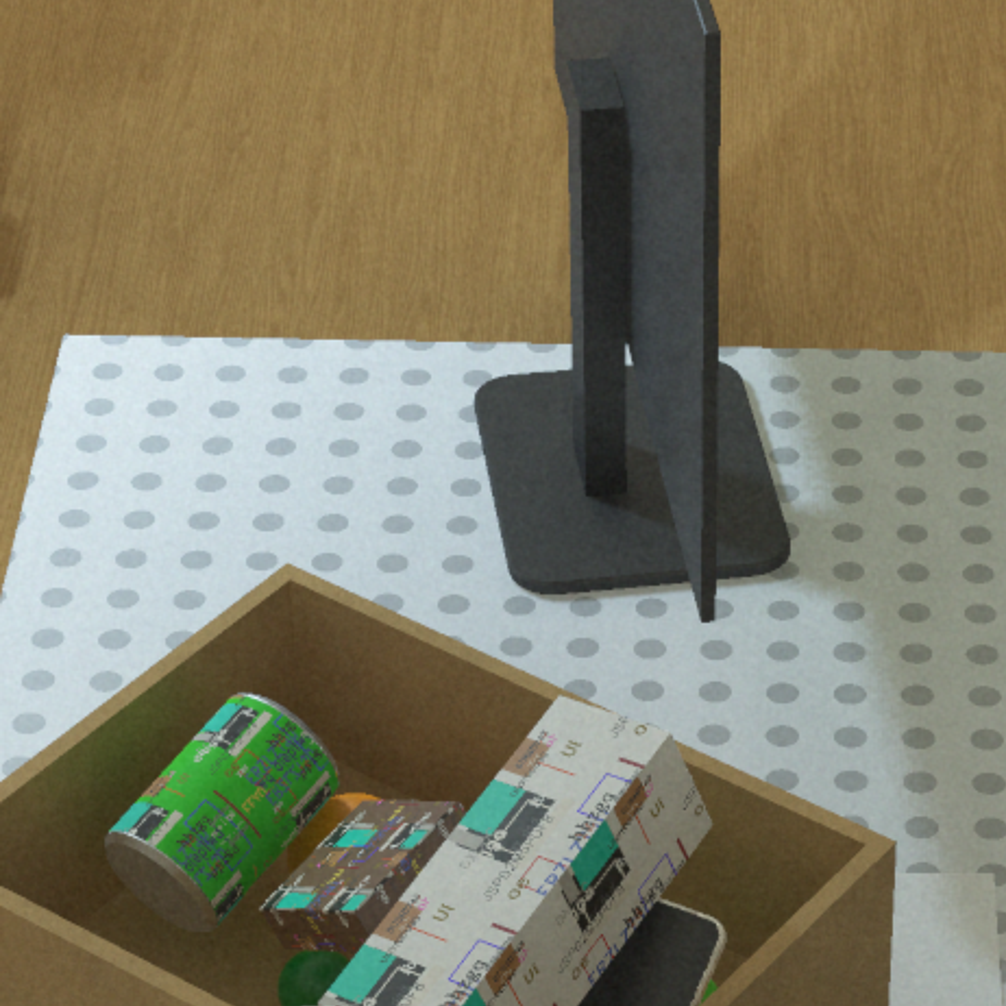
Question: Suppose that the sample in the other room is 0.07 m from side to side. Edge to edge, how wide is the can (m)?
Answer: 0.07

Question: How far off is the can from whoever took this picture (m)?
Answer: 2.15

